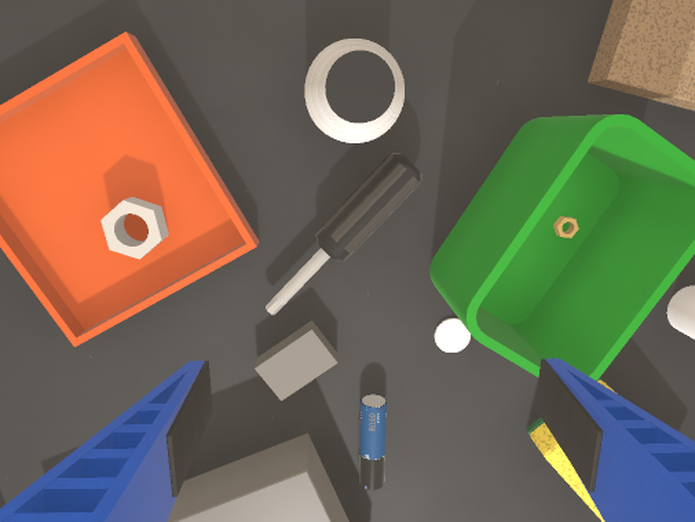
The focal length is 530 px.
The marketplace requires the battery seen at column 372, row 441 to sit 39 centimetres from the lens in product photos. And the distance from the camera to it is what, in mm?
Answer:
approx. 368mm
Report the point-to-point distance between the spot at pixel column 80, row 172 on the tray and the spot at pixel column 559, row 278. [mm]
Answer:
approx. 317mm
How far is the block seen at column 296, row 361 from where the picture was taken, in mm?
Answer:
approx. 351mm
